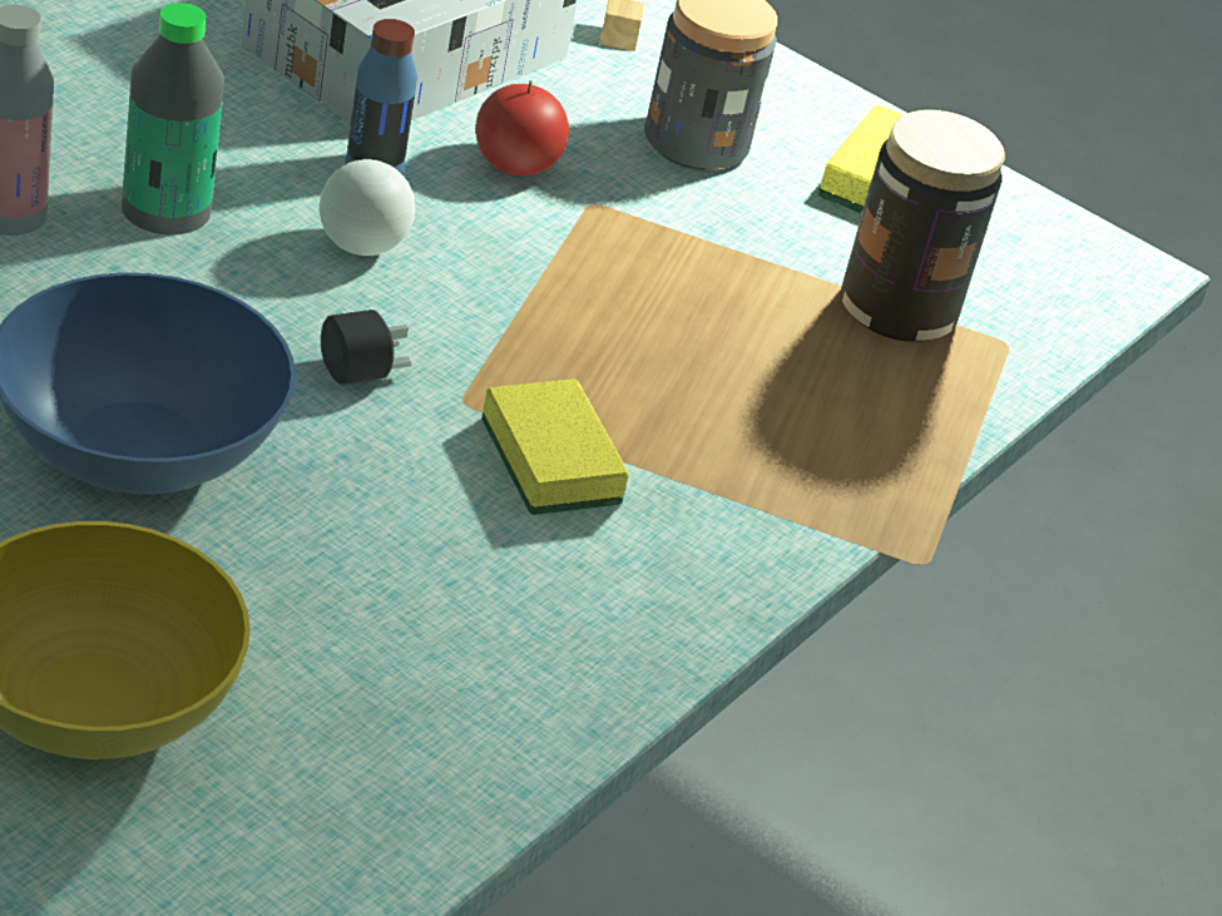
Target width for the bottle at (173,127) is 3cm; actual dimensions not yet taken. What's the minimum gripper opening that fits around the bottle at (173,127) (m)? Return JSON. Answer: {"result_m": 0.06}
